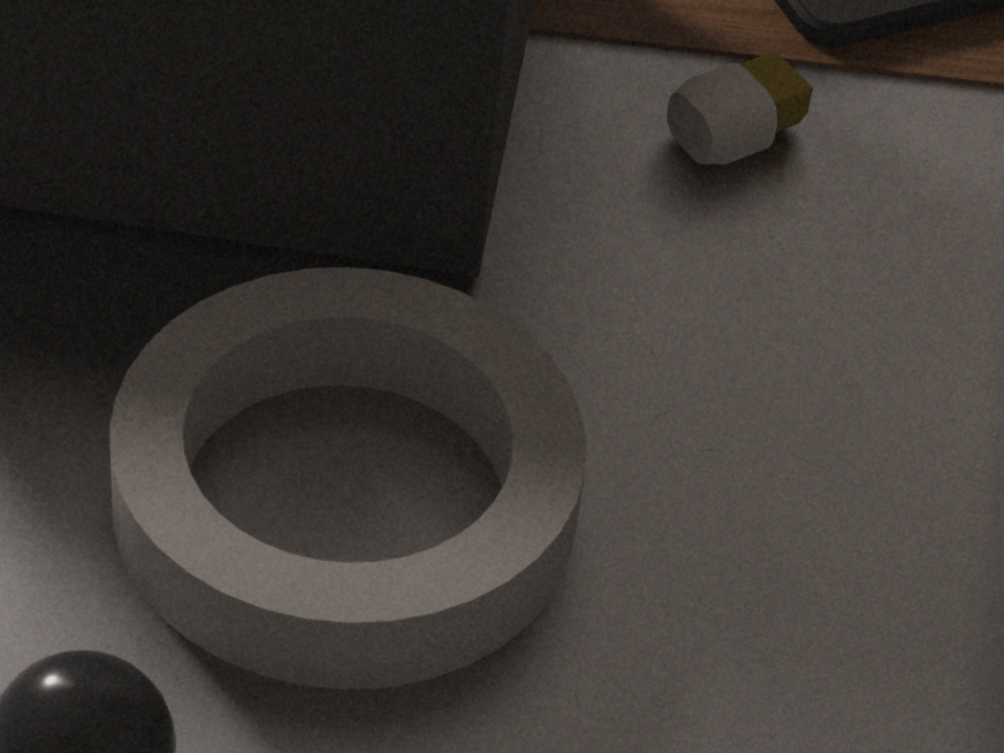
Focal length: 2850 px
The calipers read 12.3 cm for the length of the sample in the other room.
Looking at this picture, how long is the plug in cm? 3.8
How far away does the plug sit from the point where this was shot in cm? 74.1
